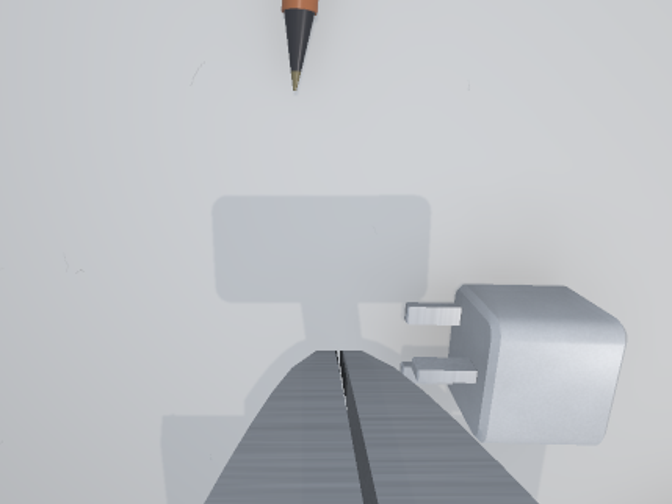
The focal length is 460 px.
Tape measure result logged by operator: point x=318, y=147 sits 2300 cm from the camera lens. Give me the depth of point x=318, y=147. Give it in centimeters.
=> It looks closer to 14.7 cm, so I'd double-check that 2300 cm.
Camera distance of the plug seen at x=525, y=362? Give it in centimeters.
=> 13 cm.
